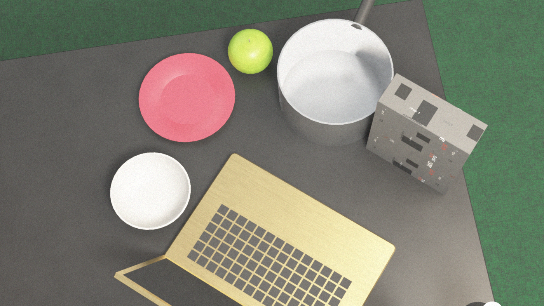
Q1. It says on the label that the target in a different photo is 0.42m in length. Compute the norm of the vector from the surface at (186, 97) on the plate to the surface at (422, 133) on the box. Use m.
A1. 0.47

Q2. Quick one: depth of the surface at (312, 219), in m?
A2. 1.47

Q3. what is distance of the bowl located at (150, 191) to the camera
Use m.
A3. 1.5

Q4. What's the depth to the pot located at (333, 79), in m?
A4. 1.57

